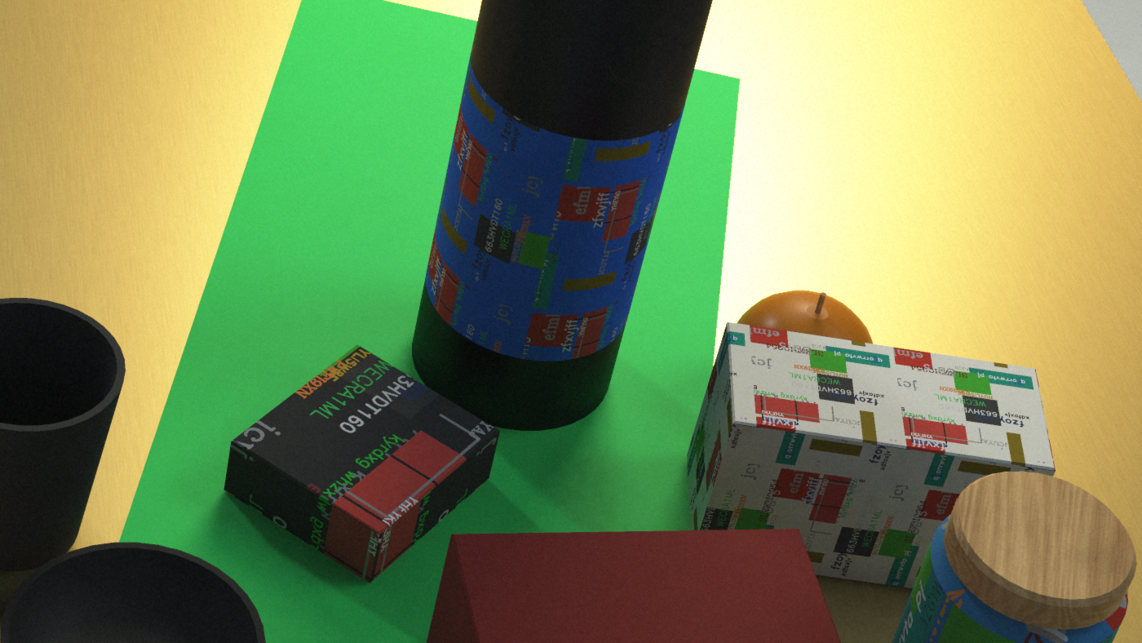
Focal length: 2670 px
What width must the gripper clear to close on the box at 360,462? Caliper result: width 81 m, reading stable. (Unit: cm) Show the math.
81 m can't be right, so I'll go by the picture.
Distance: about 107.2 cm
Edges: (277, 406), (446, 515)
Apparent size = sqrt((446 - 277)^2 + (515 - 406)^2) = 201 px
Real size = distance * apparent size / focal length = 107.2 * 201 / 2670 = 8.1 cm
